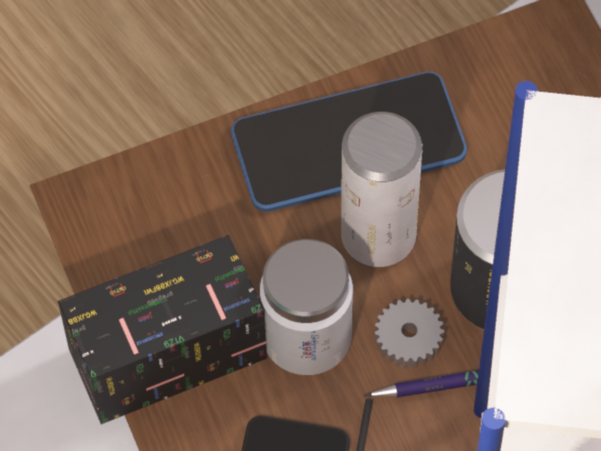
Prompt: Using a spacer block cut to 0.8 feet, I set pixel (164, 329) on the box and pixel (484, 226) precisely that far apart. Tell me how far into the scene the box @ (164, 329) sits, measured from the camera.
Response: 5.8 feet

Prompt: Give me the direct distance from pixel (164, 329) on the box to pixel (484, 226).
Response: 0.8 feet

